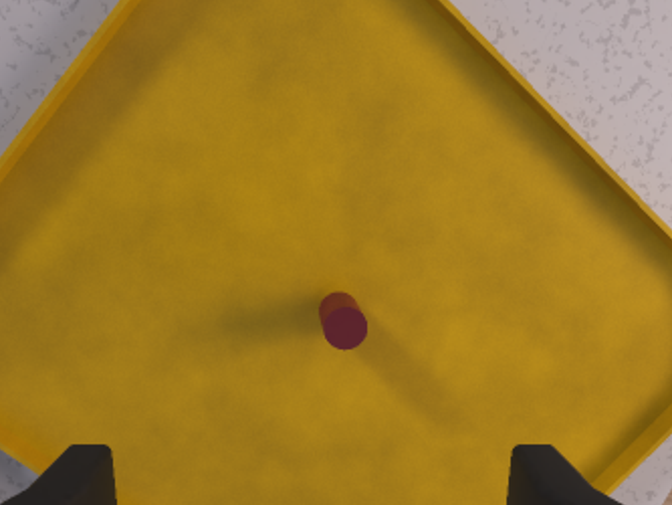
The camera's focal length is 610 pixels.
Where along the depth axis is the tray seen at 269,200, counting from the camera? The depth of the tray seen at 269,200 is 26.1 cm.
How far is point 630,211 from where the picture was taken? The range from the camera to point 630,211 is 27.7 cm.
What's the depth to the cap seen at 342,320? The camera is separated from the cap seen at 342,320 by 24.3 cm.
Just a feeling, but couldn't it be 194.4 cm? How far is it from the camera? The cap seen at 342,320 is at a depth of 24.3 cm.
